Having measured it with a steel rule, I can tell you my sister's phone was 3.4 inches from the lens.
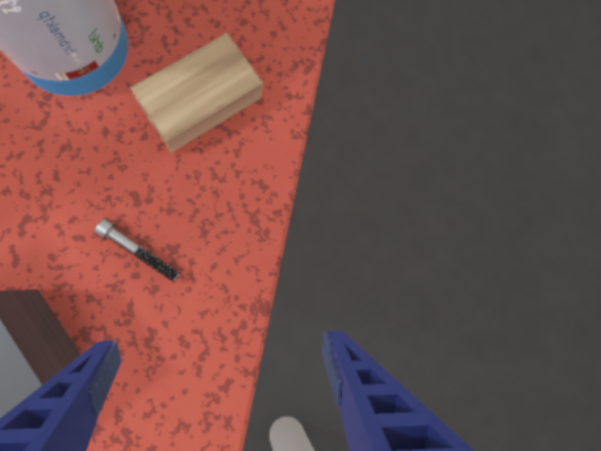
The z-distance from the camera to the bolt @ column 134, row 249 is 6.5 inches.
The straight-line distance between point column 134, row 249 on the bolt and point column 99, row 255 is 0.8 inches.
